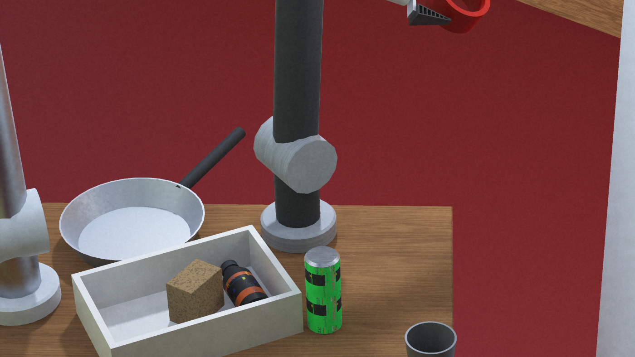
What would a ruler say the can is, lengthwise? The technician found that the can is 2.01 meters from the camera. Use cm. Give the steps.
Distance from the camera = 201.0 cm, as given
Endpoints: (321, 246), (324, 334)
Size in pixels = √((324 − 321)² + (334 − 246)²) = 88 px
Focal length ≈ 1610 px
Actual size = distance from the camera × size in pixels / focal length = 201.0 × 88 / 1610 = 11.0 cm
